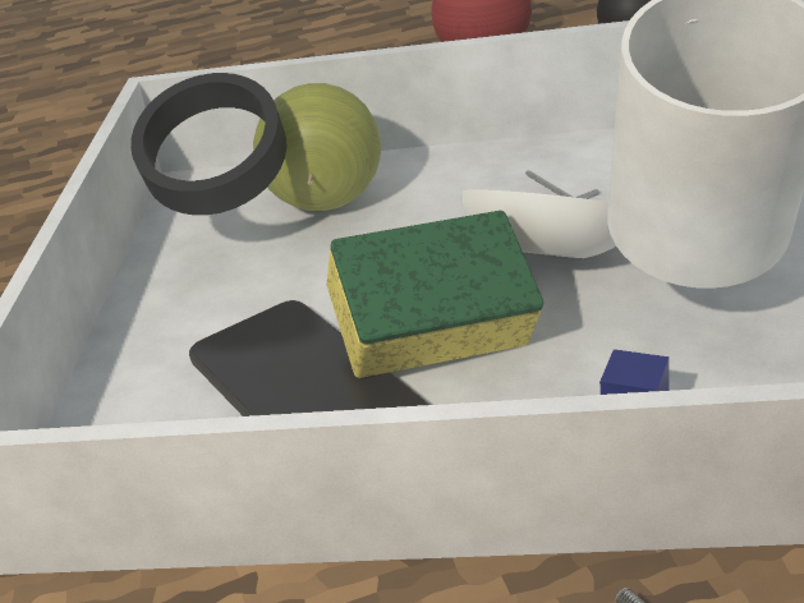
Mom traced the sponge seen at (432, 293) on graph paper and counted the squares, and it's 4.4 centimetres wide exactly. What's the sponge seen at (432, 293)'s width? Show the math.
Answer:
Physical size ≈ 4.4 cm (as stated)
There's nothing to calculate: the width is 4.4 cm.
